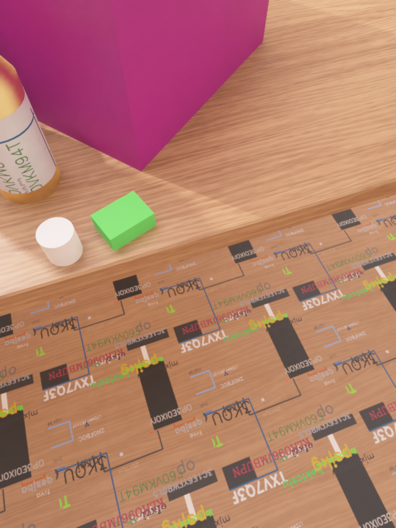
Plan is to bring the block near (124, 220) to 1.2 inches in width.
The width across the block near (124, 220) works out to 1.8 inches.
